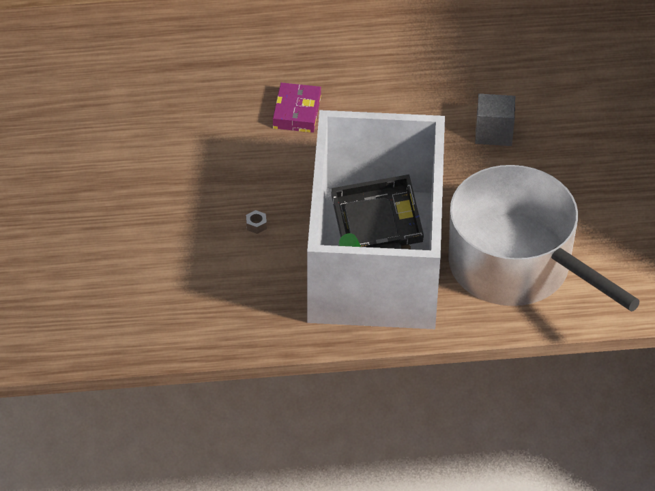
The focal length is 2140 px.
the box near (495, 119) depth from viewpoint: 3.55 meters
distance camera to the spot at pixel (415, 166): 3.47 meters
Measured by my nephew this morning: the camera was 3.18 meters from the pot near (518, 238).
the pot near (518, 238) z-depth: 3.18 meters
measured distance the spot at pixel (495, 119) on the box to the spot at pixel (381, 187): 0.25 meters
